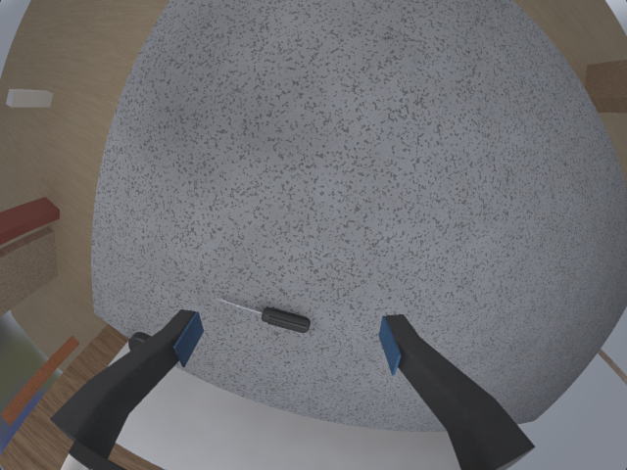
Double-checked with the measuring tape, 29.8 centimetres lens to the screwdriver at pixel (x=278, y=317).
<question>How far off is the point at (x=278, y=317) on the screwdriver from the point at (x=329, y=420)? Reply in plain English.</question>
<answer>A straight line from the point at (x=278, y=317) on the screwdriver to the point at (x=329, y=420) would be 32.3 centimetres long.</answer>
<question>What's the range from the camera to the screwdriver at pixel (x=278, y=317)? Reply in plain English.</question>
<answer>Seen from the camera, the screwdriver at pixel (x=278, y=317) lies at a depth of 29.8 centimetres.</answer>
